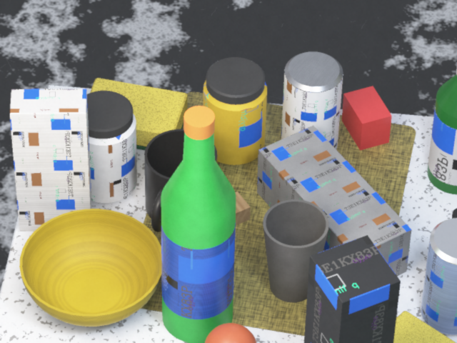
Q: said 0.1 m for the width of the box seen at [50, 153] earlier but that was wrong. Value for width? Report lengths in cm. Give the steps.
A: Depth ≈ 222.0 cm
Opposite edges: (13, 160), (89, 157)
Size in pixels = √((89 - 13)² + (160 - 157)²) = 76 px
Focal length ≈ 2060 px
Physical size = depth × size in pixels / focal length = 222.0 × 76 / 2060 = 8.2 cm
